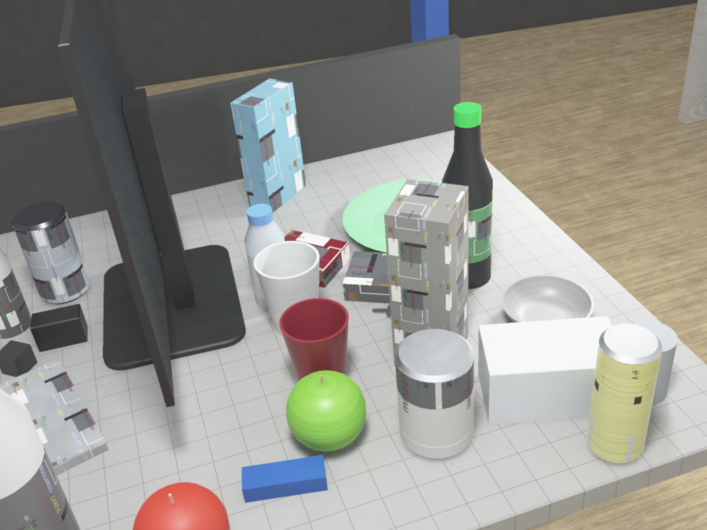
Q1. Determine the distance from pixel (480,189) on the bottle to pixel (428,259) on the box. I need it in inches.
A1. 6.7 inches.

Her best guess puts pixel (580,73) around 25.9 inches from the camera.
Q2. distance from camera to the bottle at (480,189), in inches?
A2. 36.3 inches.

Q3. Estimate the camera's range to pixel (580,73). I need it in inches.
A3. 120.3 inches.

